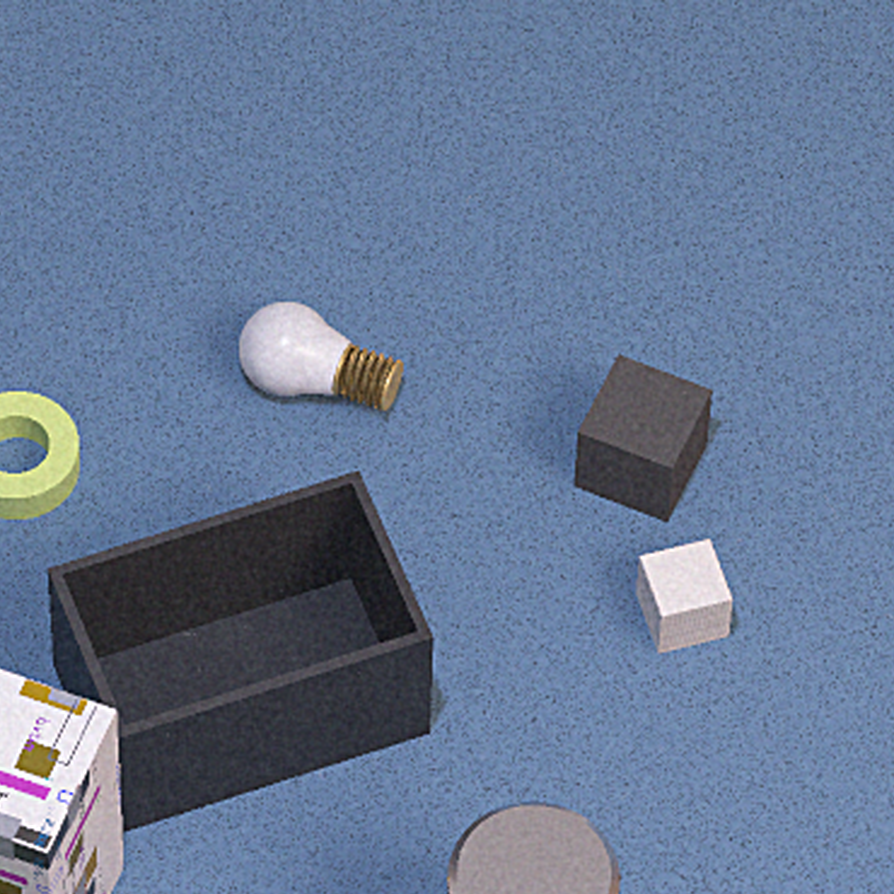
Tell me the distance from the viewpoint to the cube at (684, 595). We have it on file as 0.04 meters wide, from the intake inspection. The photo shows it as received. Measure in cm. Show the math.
Actual span ≈ 4.0 cm (as stated)
Edges: (642, 606), (726, 585)
Apparent span = √((726 − 642)² + (606 − 585)²) = 87 px
Focal length ≈ 6470 px
Depth = focal length × actual span / apparent span = 6470 × 4.0 / 87 = 297.5 cm
